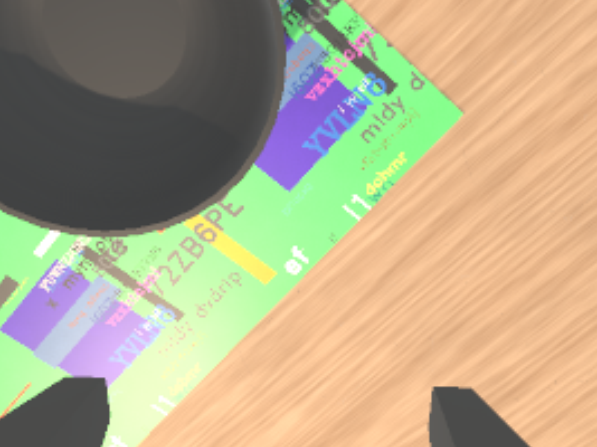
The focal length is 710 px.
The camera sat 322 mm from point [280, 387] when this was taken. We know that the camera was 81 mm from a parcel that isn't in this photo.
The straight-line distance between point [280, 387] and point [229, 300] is 50 mm.
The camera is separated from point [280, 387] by 322 mm.
